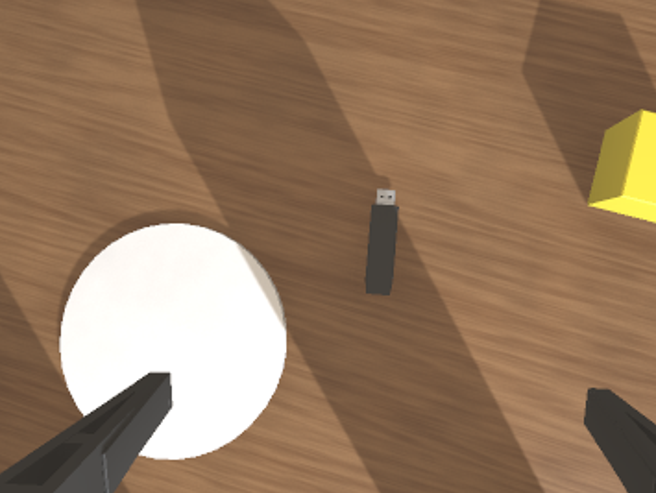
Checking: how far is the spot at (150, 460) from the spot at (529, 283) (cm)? About 18.6 centimeters
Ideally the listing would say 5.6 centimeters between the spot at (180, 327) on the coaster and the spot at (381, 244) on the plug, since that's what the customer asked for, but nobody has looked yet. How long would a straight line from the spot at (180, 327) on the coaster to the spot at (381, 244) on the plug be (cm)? About 9.8 centimeters
